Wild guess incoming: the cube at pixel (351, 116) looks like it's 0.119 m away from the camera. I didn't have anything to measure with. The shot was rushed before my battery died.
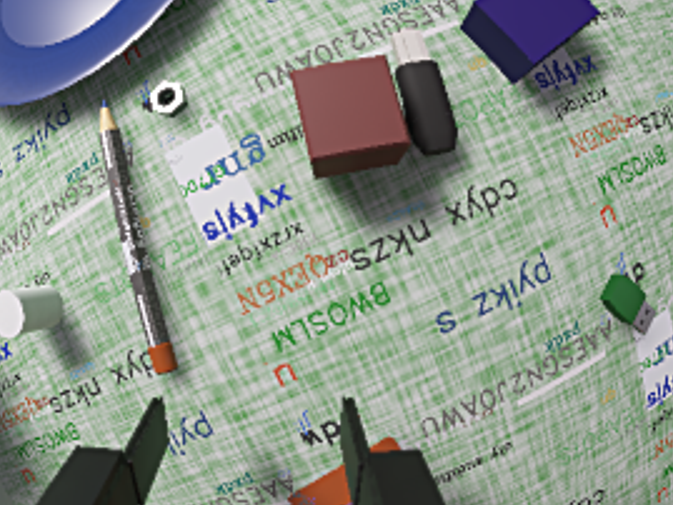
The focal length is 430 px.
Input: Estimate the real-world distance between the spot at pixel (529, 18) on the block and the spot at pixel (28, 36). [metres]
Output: 0.226
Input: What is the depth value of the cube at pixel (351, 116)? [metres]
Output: 0.131
